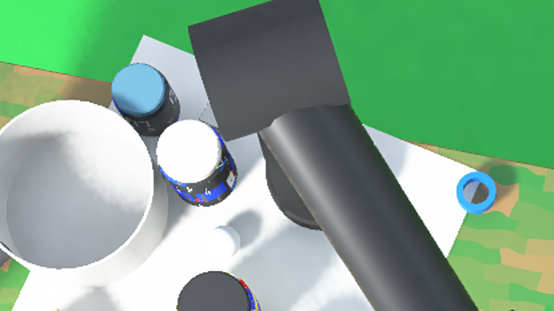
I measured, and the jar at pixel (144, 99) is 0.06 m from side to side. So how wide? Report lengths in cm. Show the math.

Real size ≈ 6.0 cm, as given
There's nothing to calculate: the width is 6.0 cm.
